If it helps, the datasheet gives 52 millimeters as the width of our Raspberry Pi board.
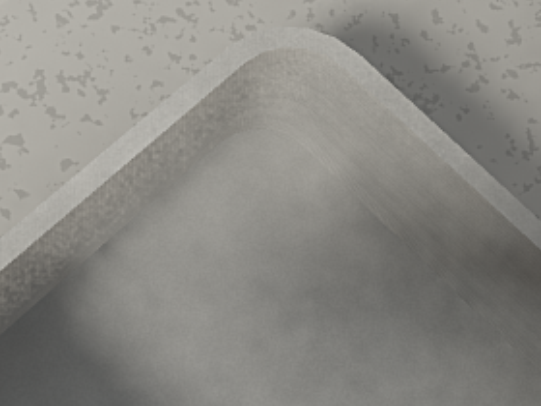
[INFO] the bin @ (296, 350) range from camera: 276 millimeters
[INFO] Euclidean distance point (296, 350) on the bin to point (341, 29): 114 millimeters
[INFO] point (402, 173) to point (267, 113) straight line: 48 millimeters
